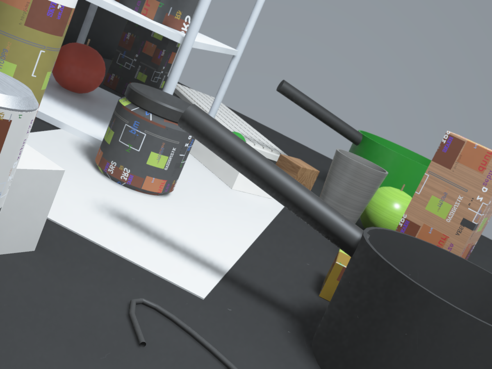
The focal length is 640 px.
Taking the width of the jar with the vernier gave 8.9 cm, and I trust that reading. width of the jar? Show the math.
True size ≈ 8.9 cm, as given
So the width is 8.9 cm.
